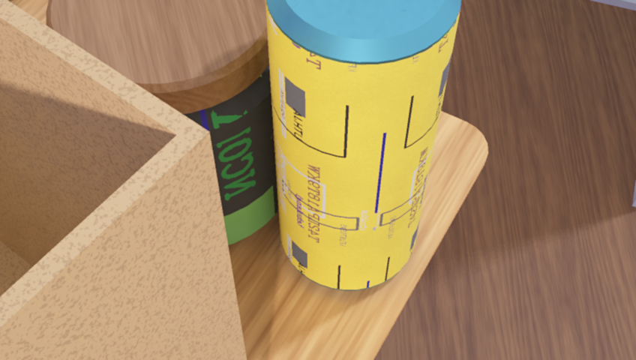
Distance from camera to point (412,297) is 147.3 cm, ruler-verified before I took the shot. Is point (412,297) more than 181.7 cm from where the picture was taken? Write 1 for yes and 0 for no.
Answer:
0
